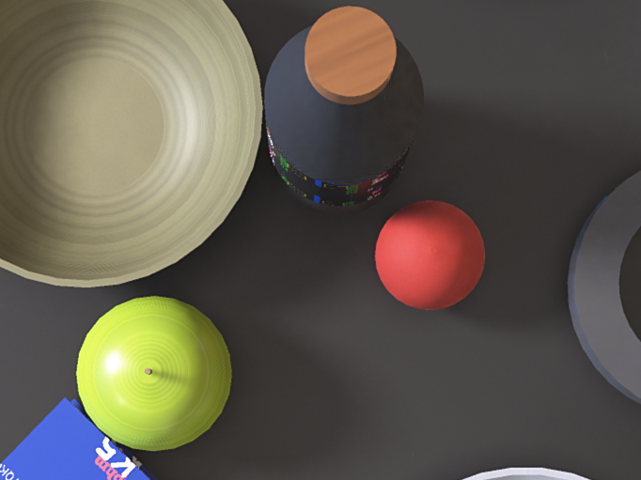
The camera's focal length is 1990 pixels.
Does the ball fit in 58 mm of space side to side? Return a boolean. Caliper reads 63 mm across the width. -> False
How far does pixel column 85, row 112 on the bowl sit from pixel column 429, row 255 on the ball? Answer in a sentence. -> I get 233 mm.
